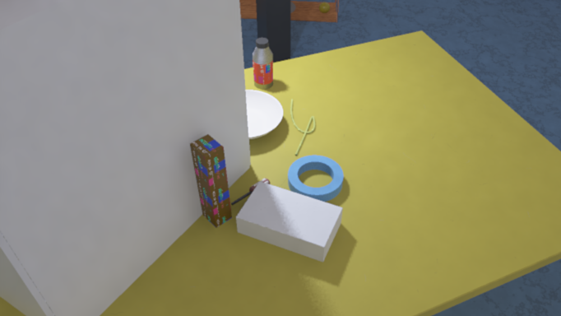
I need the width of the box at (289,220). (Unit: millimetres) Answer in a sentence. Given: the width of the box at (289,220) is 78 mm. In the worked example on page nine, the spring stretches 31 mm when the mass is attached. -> You said it's 78 mm.
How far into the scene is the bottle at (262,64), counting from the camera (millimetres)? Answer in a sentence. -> The depth is 893 mm.
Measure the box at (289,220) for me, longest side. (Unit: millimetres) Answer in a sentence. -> It's 131 mm long.
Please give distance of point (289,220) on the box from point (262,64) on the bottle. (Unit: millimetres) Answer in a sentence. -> I get 342 mm.
